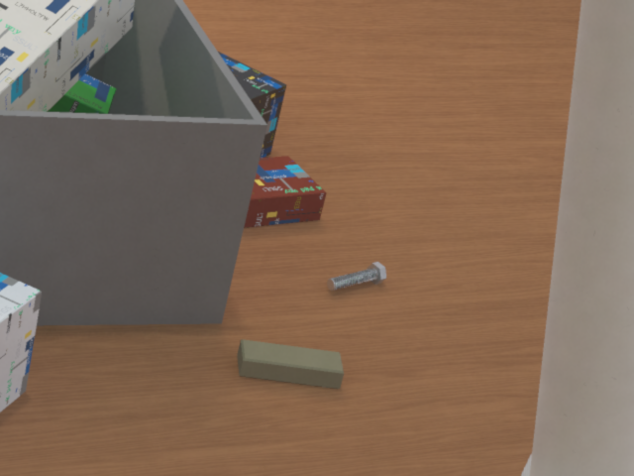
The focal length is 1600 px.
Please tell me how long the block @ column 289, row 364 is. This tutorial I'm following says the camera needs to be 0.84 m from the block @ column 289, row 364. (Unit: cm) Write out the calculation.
Depth: about 115.9 cm
Opposite edges: (237, 357), (342, 371)
Size in pixels = sqrt((342 - 237)^2 + (371 - 357)^2) = 106 px
Real size = depth * size in pixels / focal length = 115.9 * 106 / 1600 = 7.7 cm
